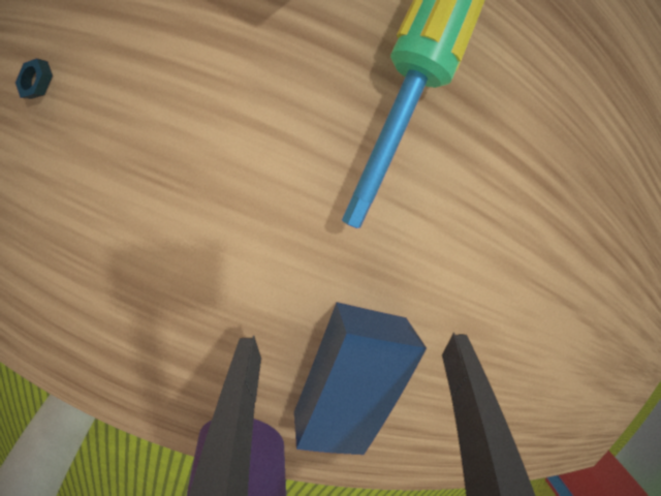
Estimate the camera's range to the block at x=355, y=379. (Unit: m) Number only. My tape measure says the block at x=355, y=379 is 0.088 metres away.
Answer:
0.088
